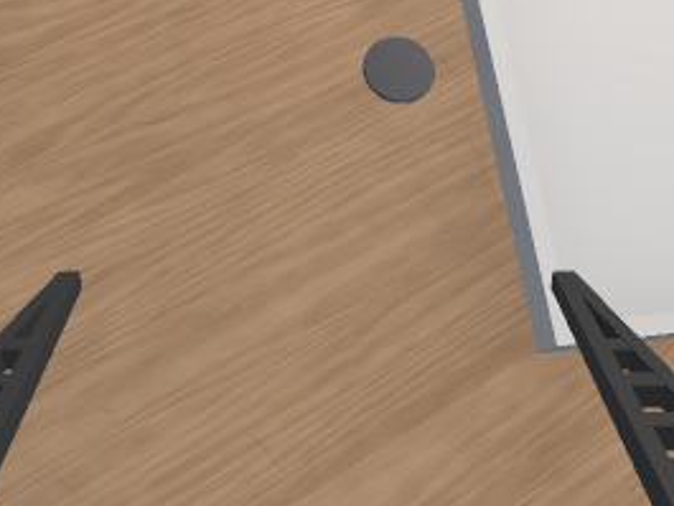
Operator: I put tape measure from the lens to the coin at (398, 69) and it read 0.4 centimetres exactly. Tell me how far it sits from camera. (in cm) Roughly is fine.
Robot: That 0.4 centimetres doesn't fit this picture. I'd estimate 28 centimetres.
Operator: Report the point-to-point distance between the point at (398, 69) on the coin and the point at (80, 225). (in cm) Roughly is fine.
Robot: 12 centimetres
